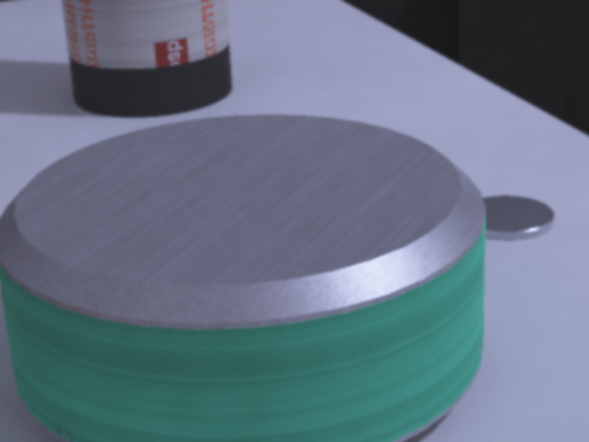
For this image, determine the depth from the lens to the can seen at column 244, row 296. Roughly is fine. 18 cm.
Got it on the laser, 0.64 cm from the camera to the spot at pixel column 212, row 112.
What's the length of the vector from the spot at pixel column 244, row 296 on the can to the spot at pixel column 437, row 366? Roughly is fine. 4 cm.
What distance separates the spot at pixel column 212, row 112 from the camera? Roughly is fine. 0.64 cm can't be right. It looks like about 36 cm.
